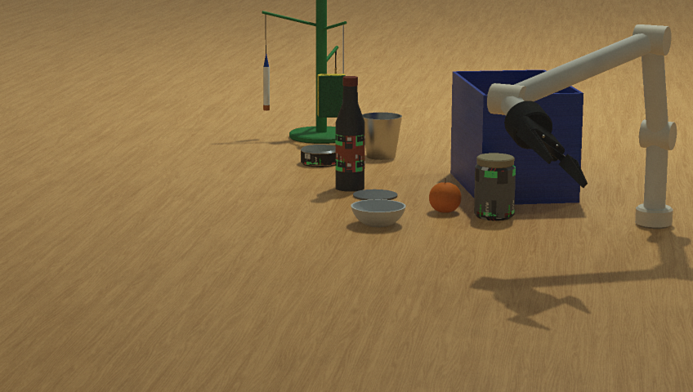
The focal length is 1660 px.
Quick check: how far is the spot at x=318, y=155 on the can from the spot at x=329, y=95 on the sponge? They're about 0.25 meters apart.
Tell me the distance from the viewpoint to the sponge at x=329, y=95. About 3.81 meters.
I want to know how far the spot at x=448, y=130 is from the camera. Roughly 4.03 meters from the viewpoint.
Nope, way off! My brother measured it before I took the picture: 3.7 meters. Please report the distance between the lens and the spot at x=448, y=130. 3.7 meters from the camera.
